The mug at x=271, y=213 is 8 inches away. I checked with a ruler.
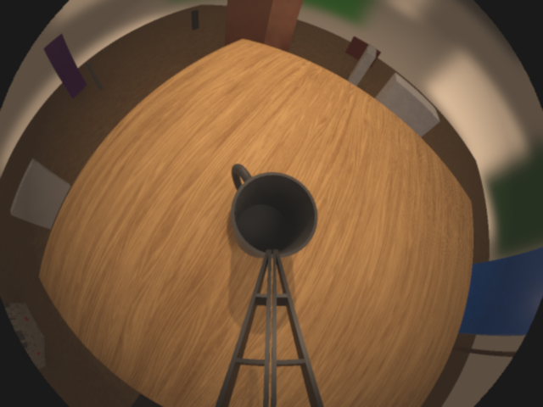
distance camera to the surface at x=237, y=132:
9.2 inches
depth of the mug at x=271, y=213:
8 inches
